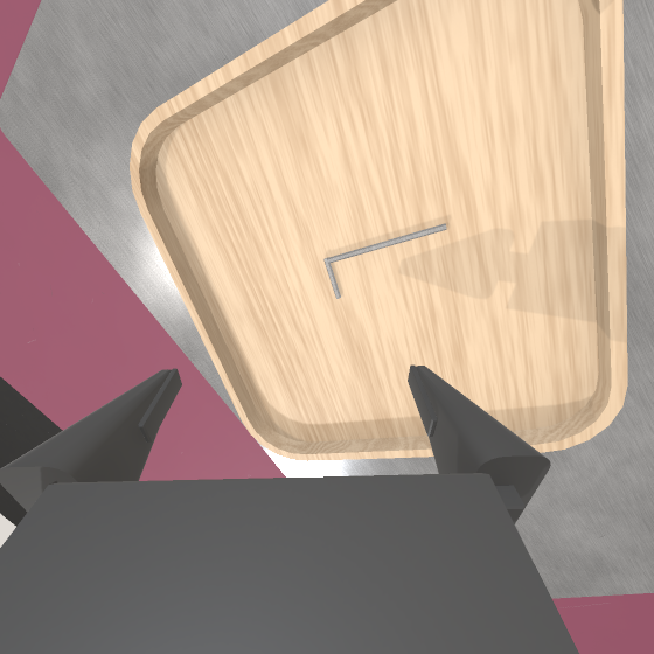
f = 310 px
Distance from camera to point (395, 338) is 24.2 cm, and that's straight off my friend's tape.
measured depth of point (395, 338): 24.2 cm
